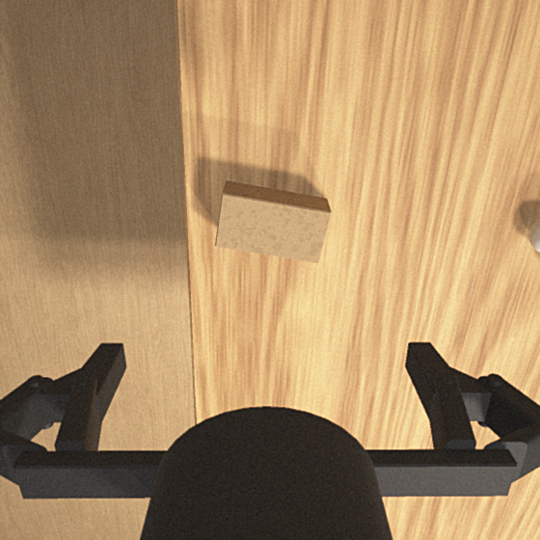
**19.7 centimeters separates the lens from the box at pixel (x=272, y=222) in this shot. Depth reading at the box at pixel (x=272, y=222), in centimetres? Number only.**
19.7

